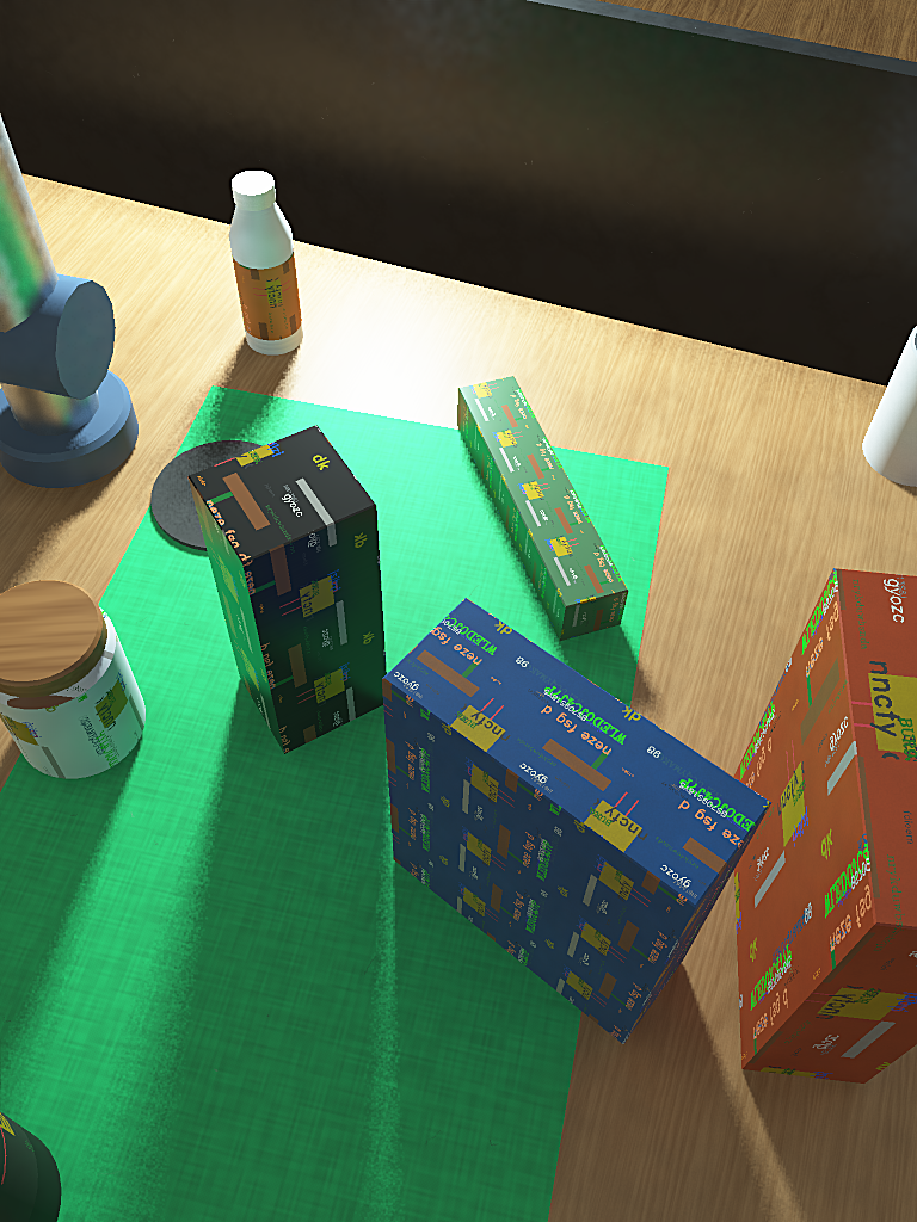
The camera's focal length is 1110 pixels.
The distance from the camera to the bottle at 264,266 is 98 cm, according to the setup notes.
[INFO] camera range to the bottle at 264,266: 98 cm.
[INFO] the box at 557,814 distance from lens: 54 cm.
